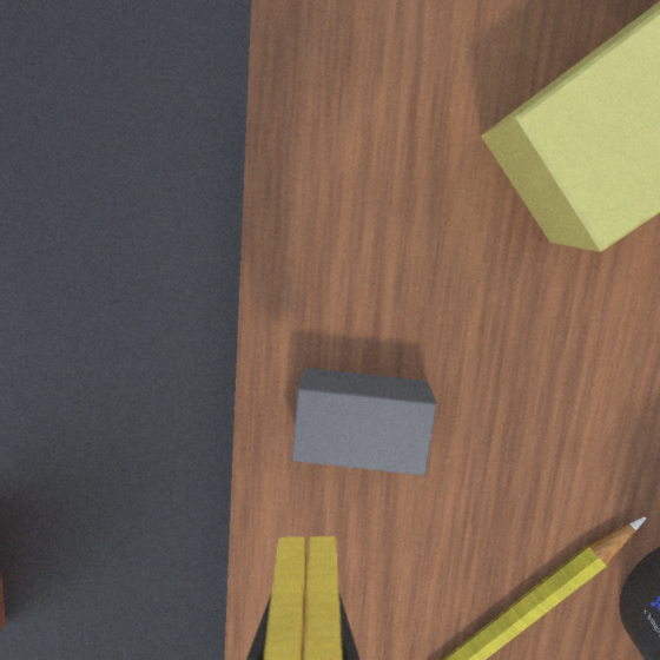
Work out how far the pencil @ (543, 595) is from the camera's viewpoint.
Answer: 8.3 inches
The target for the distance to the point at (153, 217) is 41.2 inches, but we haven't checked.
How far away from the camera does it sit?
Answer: 42.5 inches
